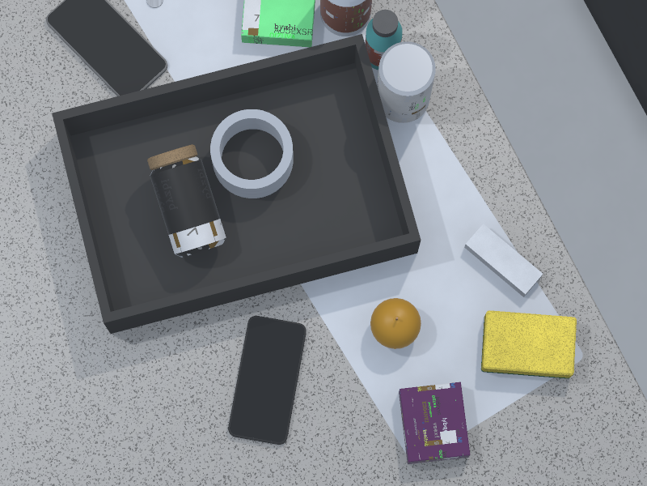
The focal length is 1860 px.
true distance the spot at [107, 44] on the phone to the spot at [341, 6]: 0.3 m
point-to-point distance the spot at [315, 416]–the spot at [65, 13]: 0.58 m
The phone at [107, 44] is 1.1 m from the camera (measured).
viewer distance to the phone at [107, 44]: 1.1 m
